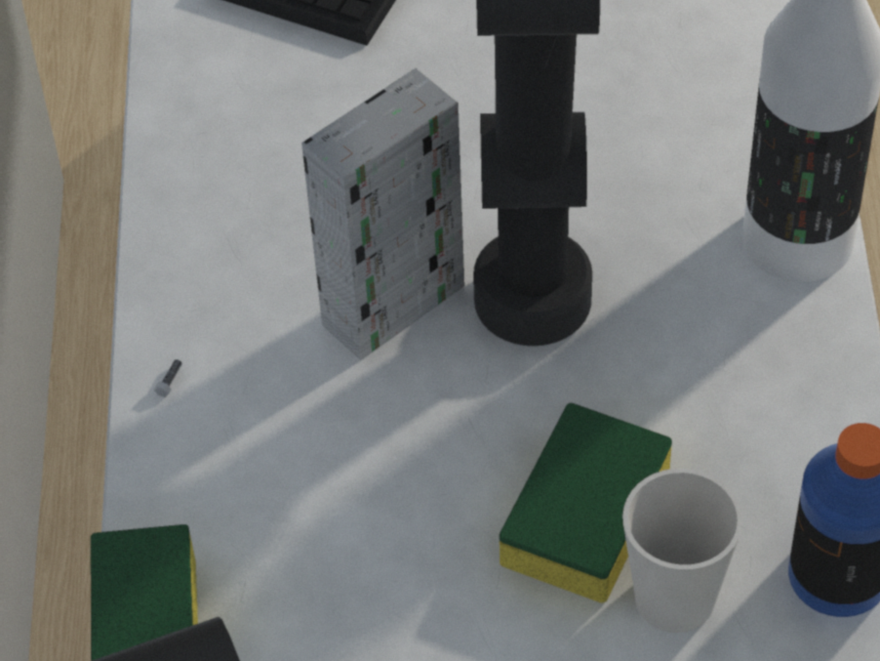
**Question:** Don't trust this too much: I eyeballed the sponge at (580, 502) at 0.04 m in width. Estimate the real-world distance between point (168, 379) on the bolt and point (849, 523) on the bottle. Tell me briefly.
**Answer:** 0.46 m or so.

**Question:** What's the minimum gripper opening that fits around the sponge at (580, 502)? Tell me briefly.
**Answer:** Probably around 0.06 m.

